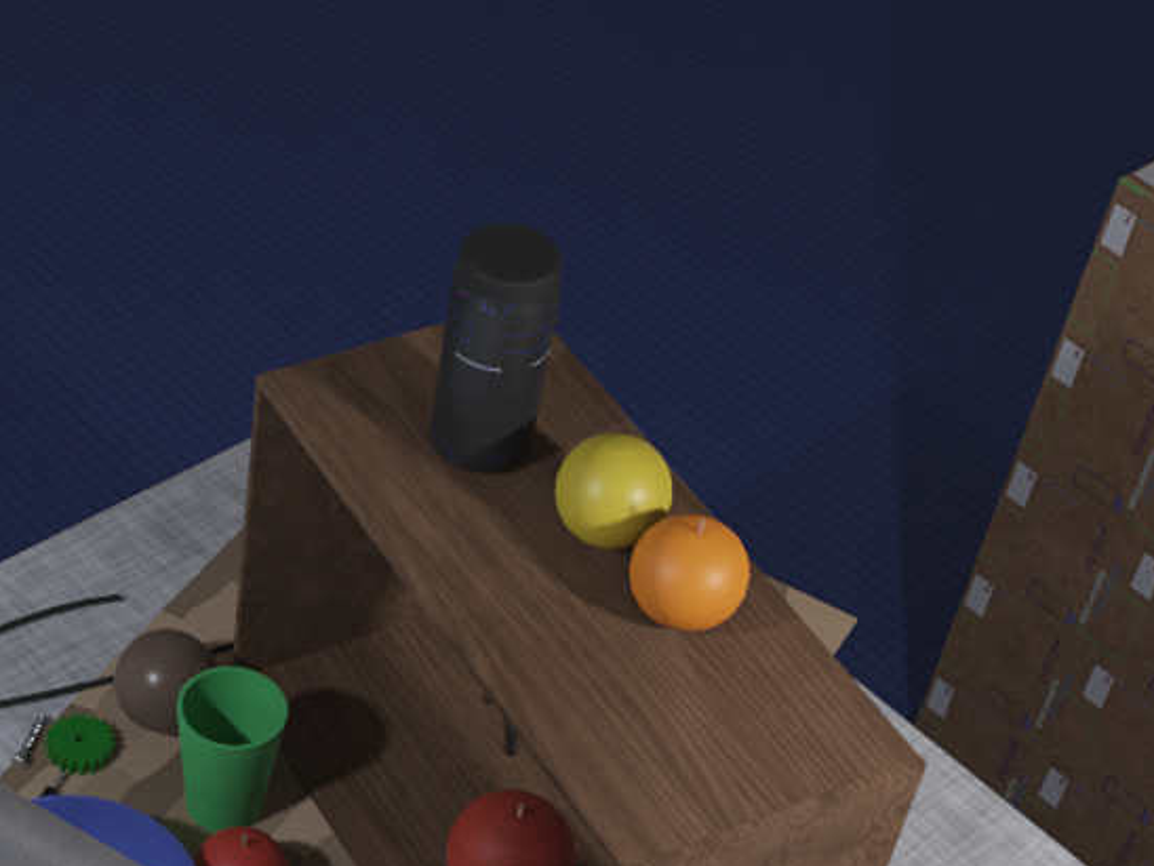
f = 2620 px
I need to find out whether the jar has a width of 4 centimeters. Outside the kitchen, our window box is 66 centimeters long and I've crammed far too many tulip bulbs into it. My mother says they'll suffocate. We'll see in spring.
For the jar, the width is 6 centimeters.
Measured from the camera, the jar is 147 centimeters away.
